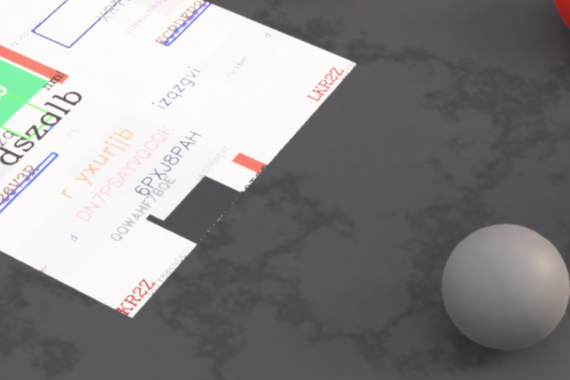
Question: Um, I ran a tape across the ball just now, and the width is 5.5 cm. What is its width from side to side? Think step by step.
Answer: Real size ≈ 5.5 cm (given)
Answer: 5.5 cm
